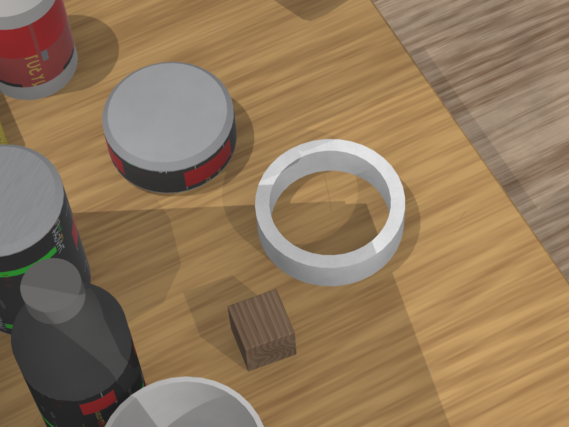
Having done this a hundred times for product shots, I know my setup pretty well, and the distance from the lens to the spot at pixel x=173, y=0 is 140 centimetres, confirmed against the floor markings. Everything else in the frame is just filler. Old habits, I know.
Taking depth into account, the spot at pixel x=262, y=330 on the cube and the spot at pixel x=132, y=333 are 12 centimetres apart.
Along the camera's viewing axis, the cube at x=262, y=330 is 117.4 centimetres out.
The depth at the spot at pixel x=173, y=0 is 140 centimetres.
